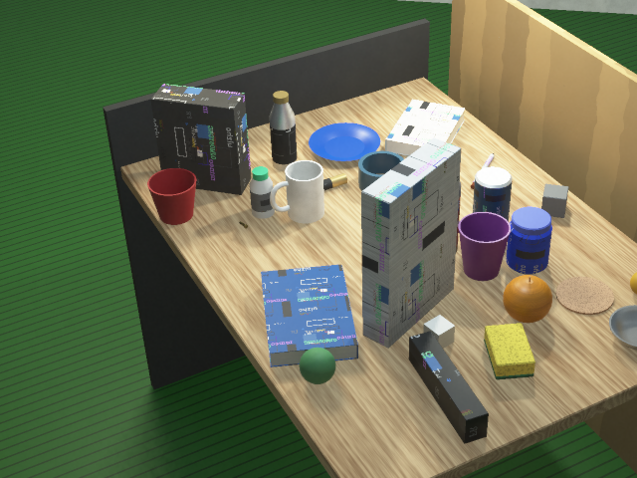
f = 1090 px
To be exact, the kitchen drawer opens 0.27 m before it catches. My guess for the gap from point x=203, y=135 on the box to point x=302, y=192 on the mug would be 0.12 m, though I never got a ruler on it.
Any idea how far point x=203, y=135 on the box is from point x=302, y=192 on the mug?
0.23 m
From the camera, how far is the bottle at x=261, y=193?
2.04 m
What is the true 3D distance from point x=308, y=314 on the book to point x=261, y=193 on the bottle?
0.33 m
